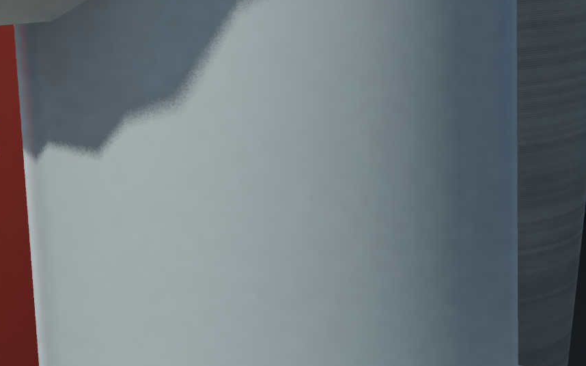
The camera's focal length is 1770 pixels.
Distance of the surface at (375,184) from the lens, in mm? 259 mm
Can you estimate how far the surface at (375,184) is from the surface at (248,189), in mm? 19 mm
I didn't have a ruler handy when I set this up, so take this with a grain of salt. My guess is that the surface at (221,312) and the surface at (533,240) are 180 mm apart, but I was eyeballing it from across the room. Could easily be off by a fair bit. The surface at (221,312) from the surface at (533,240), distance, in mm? 165 mm
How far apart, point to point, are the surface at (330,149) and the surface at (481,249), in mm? 34 mm
